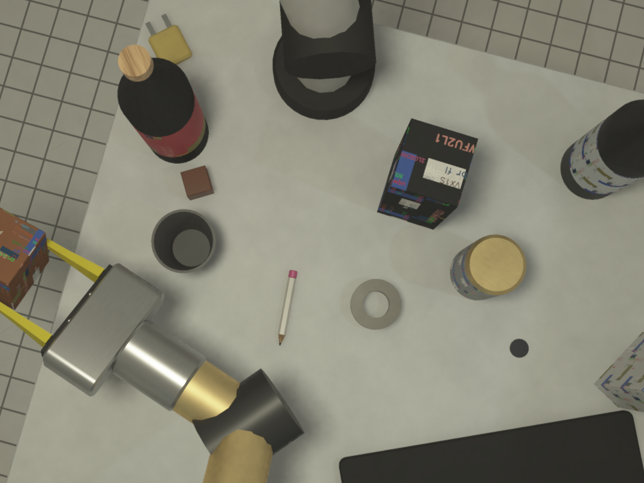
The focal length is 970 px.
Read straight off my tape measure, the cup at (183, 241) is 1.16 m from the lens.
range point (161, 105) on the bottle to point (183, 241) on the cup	0.24 m.
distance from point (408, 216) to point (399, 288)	0.09 m.
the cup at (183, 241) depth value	1.16 m.
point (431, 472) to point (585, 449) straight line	0.18 m.
